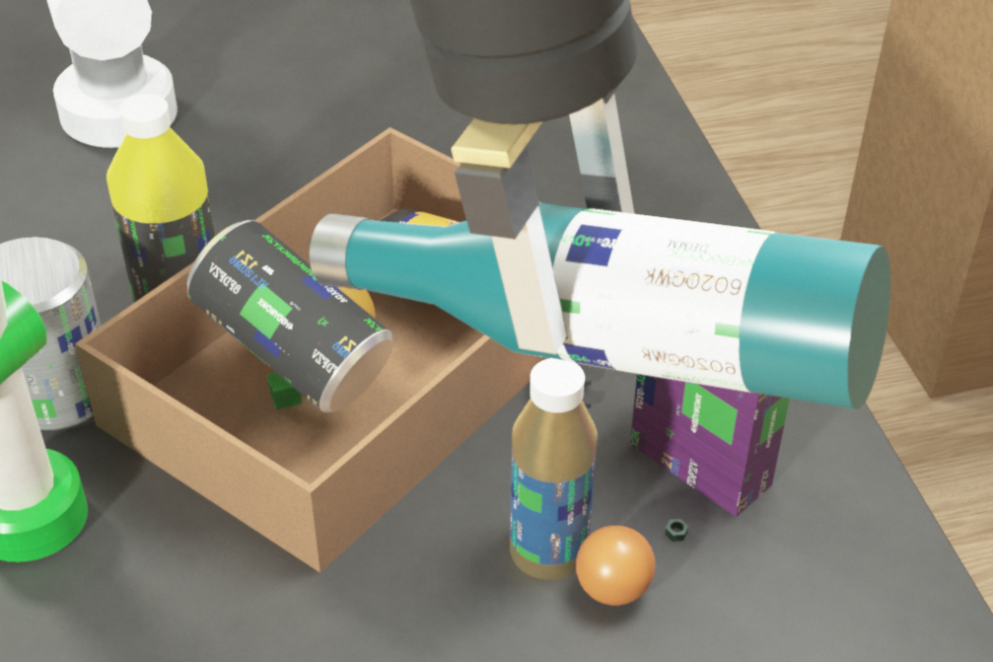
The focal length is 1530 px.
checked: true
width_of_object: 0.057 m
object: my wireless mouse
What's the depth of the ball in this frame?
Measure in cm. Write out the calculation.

True size ≈ 4.6 cm
Opposite edges: (576, 565), (654, 565)
Apparent size = 654 - 576 = 78 px
Depth = focal length * true size / apparent size = 1530 * 4.6 / 78 = 90.2 cm
